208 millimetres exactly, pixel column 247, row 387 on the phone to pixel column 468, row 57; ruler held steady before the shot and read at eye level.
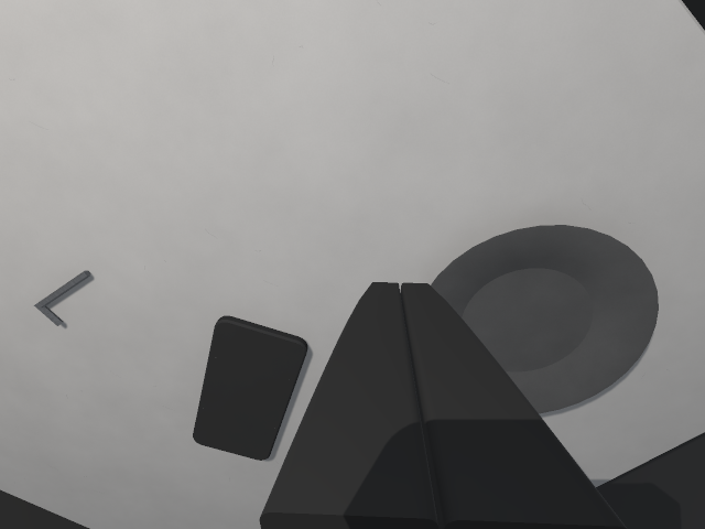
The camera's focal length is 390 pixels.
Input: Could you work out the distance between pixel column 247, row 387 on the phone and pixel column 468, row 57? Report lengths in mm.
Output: 208
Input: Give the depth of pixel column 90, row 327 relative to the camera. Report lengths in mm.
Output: 230
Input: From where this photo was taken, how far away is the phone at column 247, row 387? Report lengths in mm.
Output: 236
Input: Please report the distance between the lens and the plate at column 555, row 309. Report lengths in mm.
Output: 200
